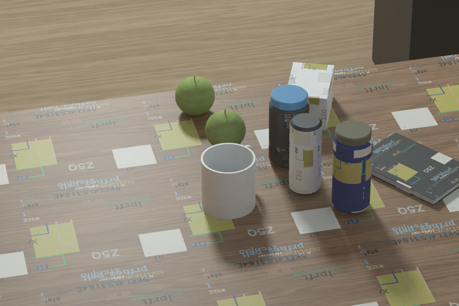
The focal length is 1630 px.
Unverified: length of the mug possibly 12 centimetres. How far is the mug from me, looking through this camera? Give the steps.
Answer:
True span ≈ 12.7 cm
Edges: (228, 143), (228, 219)
Span in the image = 219 − 143 = 76 px
Depth = focal length × true span ÷ span in the image = 1630 × 12.7 ÷ 76 = 272.4 cm
